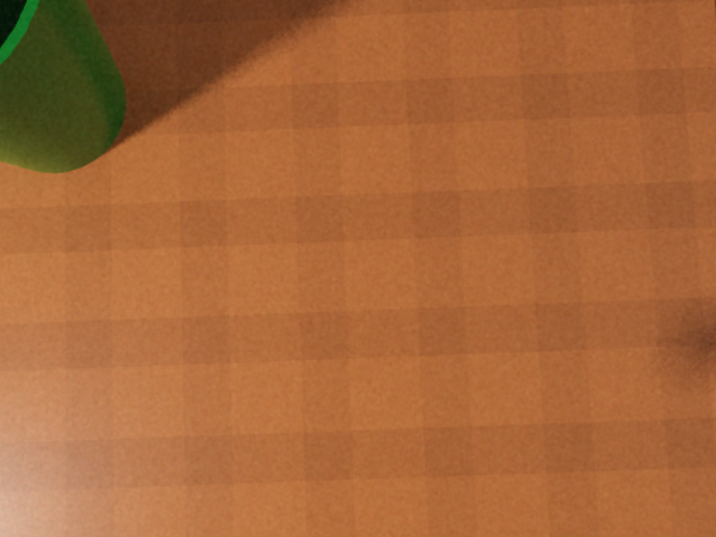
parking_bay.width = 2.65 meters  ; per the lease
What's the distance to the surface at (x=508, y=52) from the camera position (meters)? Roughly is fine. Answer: about 0.3 meters
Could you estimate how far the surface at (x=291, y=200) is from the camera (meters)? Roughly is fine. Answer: about 0.3 meters
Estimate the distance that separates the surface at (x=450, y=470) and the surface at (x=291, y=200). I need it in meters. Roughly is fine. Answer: about 0.12 meters
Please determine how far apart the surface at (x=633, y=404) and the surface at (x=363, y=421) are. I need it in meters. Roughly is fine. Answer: about 0.1 meters
